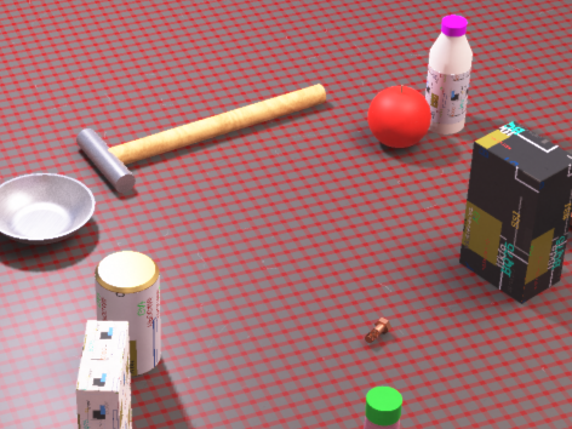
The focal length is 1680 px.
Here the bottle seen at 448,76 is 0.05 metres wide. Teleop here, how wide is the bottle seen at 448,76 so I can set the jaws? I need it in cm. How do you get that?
Actual size = 5.0 cm (your figure)
No estimate is needed, so the answer is 5.0 cm.
